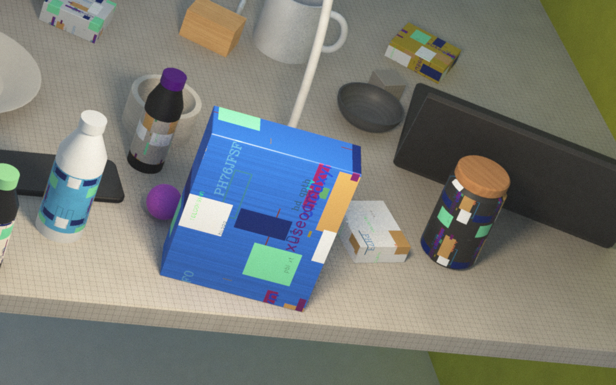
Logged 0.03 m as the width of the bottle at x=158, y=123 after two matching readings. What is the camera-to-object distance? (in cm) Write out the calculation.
True size = 3.0 cm, as given
Edge pixels: (141, 114), (176, 126)
Size in the image = sqrt((176 - 141)^2 + (126 - 114)^2) = 37 px
Focal length: about 1960 px
Depth = focal length * true size / size in the image = 1960 * 3.0 / 37 = 158.9 cm
